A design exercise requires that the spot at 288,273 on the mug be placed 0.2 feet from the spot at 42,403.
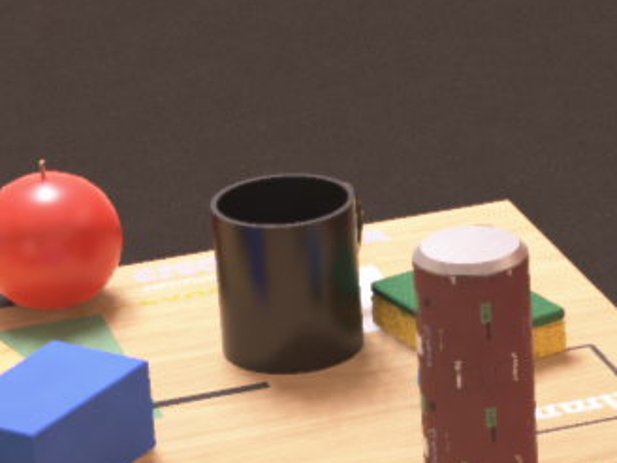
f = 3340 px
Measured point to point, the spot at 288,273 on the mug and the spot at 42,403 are 0.6 feet apart.
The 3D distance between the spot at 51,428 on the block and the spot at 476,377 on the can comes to 0.7 feet.
